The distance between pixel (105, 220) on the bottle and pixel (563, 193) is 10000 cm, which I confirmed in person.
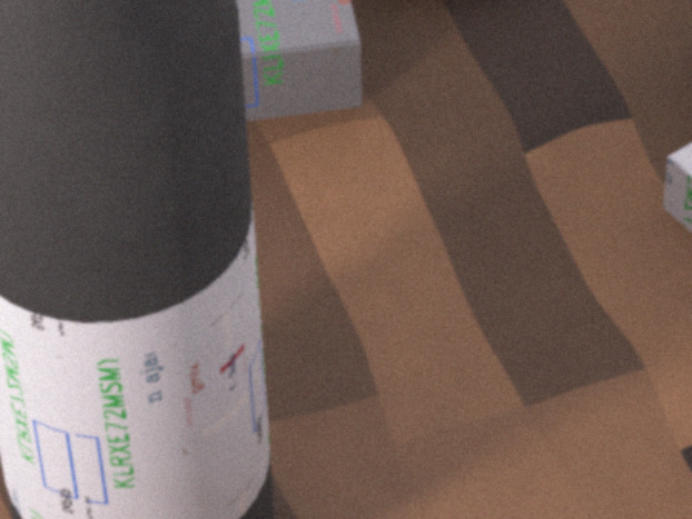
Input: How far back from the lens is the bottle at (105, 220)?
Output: approx. 76 cm
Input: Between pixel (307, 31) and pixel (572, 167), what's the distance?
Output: approx. 12 cm
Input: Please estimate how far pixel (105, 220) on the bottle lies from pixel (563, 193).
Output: That 10000 cm doesn't fit this picture. I'd estimate 32 cm.
